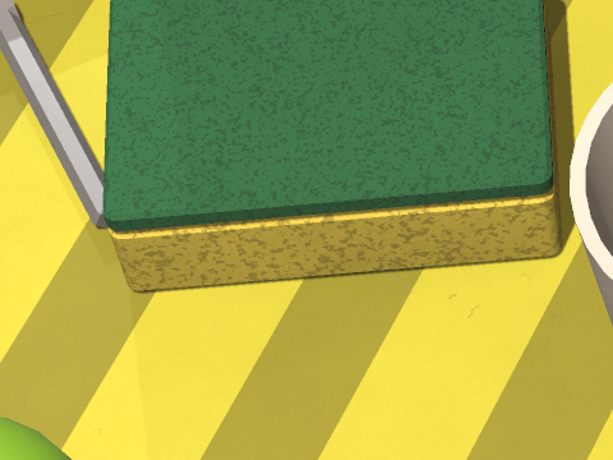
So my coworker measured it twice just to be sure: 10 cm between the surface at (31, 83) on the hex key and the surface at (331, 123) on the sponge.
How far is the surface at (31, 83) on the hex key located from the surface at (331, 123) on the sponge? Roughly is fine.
10 cm

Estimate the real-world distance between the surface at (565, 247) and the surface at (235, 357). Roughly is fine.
about 9 cm

